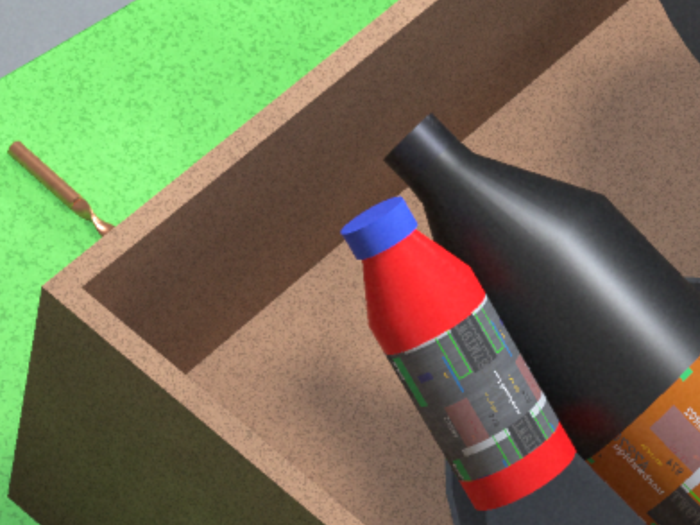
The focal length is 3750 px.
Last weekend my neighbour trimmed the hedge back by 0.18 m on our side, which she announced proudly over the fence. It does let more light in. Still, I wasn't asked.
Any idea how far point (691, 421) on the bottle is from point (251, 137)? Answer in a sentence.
The vector from point (691, 421) on the bottle to point (251, 137) has a length of 0.23 m.
